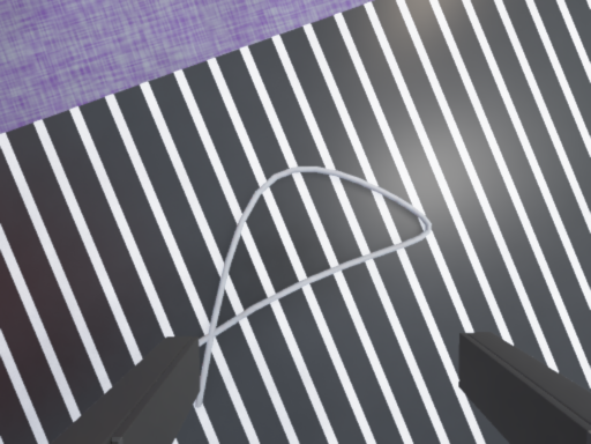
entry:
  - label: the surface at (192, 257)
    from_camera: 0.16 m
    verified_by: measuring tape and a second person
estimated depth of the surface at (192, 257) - 0.16 m
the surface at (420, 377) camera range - 0.17 m
